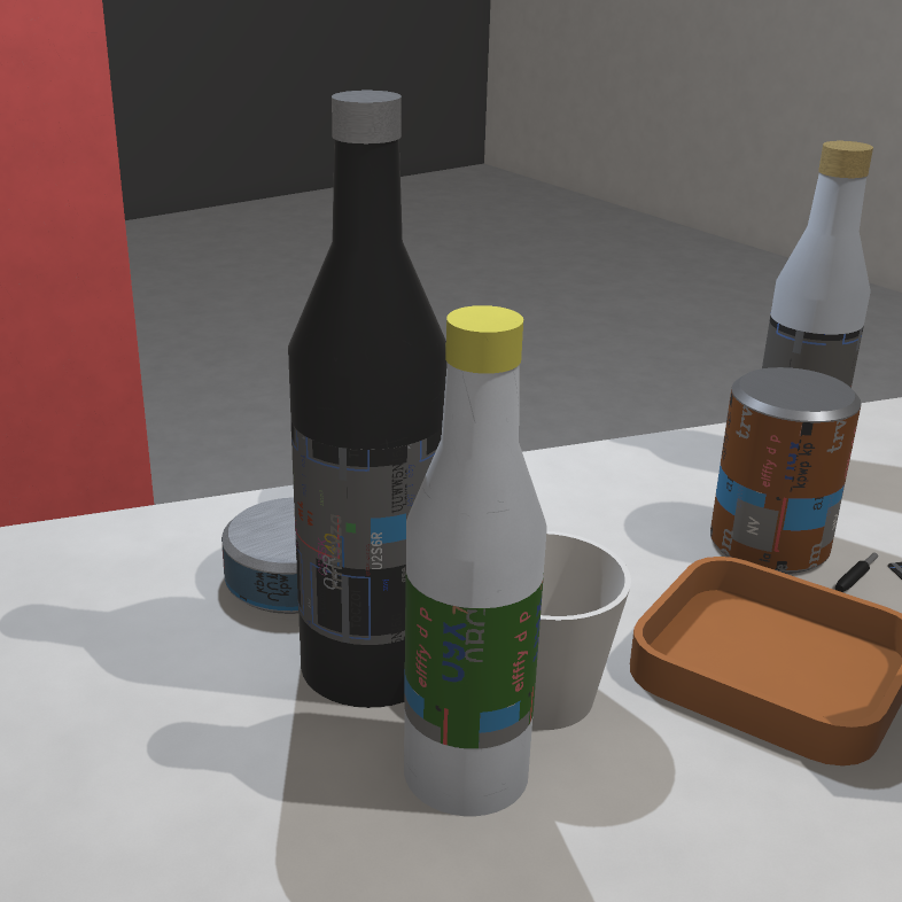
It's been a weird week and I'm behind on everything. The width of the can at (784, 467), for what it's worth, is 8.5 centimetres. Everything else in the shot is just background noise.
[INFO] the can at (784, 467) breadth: 8.5 centimetres
